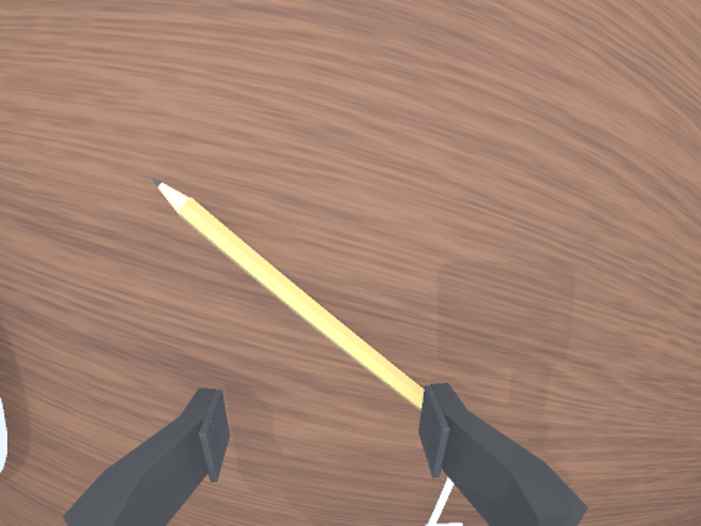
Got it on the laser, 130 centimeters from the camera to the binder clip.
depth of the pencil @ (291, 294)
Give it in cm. The depth is 12.9 centimetres.
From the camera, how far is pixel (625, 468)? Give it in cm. I'd estimate 17.7 centimetres.
